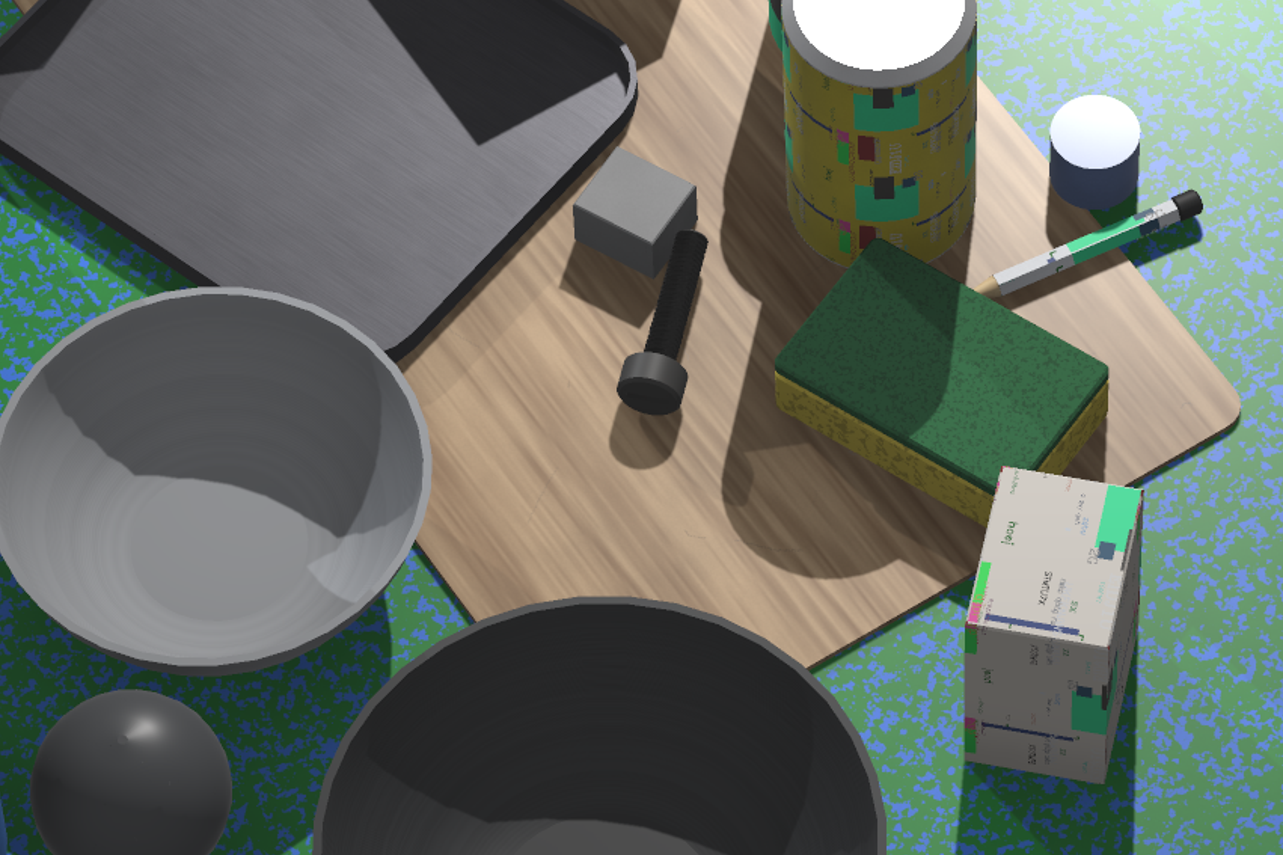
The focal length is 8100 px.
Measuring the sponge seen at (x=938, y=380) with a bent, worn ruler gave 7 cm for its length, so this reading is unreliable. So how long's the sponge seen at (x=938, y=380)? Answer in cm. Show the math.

Distance from the camera ≈ 276.2 cm
Opposite edges: (812, 312), (1070, 459)
Size in pixels = sqrt((1070 - 812)^2 + (459 - 312)^2) = 297 px
True size = distance from the camera * size in pixels / focal length = 276.2 * 297 / 8100 = 10.1 cm
